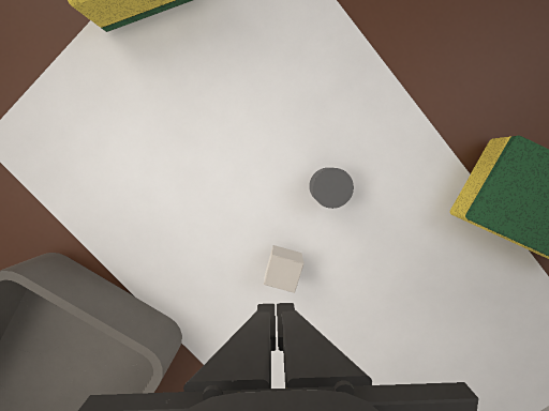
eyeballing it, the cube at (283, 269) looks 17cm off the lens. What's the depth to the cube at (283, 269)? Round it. 21cm.
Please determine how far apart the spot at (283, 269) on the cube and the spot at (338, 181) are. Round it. 8cm.
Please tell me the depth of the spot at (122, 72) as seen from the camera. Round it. 22cm.
